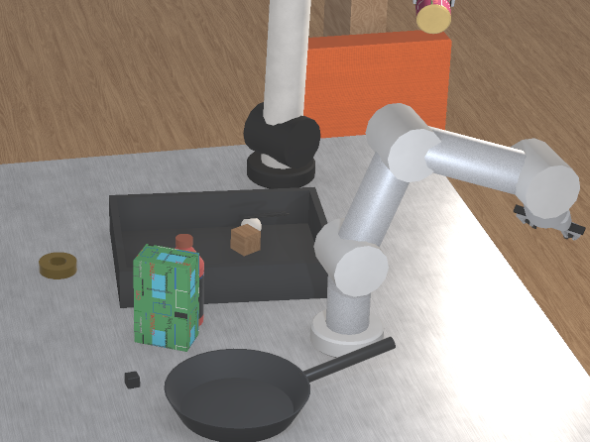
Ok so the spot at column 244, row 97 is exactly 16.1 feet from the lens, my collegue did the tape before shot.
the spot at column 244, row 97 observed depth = 16.1 feet
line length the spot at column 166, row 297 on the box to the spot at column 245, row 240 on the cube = 0.9 feet
